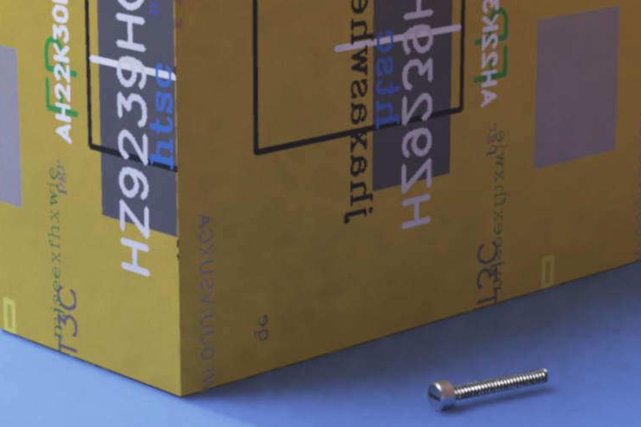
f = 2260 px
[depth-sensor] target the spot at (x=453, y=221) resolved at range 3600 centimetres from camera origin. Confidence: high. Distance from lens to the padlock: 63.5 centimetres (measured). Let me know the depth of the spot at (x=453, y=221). 3600 centimetres can't be right. It looks like about 48.8 centimetres.
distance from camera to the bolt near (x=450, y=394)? around 43.4 centimetres
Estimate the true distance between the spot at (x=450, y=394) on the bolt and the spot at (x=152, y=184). around 7 centimetres
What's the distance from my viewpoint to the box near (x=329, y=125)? around 45.7 centimetres
